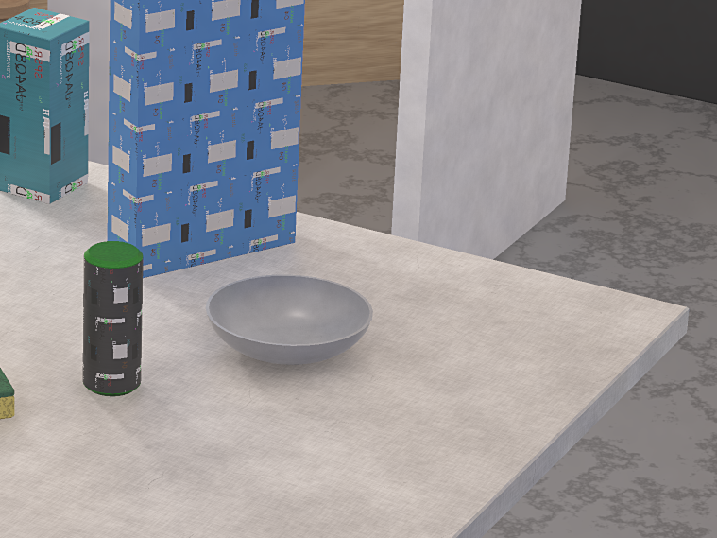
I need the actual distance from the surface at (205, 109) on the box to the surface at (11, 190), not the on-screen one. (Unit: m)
~0.31m
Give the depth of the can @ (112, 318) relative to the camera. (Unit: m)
~2.66m
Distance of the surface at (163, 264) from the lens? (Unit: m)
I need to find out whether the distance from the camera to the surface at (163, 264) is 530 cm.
~2.94m
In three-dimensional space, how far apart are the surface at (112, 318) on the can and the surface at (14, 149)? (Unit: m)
~0.48m
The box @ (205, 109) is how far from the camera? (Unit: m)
~2.9m
